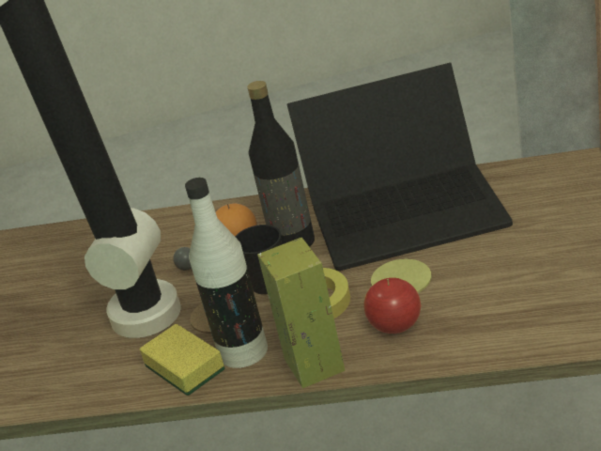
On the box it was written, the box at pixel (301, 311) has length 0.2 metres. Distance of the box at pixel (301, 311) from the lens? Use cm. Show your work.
Actual size ≈ 20.0 cm (given)
Edge pixels: (285, 243), (321, 381)
Apparent size = √((321 − 285)² + (381 − 243)²) = 143 px
Focal length ≈ 1070 px
Distance from the camera = focal length × actual size / apparent size = 1070 × 20.0 / 143 = 149.7 cm
